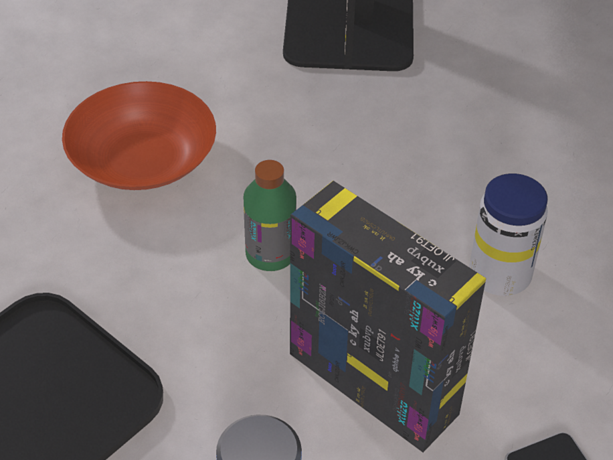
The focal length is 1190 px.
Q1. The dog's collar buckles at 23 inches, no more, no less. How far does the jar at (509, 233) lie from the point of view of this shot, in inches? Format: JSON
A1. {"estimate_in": 47.2}

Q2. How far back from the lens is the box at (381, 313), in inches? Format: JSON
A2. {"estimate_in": 41.5}

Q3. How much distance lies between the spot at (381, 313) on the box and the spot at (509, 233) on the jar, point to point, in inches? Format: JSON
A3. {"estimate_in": 8.4}

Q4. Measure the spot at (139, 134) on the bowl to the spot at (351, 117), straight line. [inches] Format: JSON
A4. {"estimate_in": 10.2}

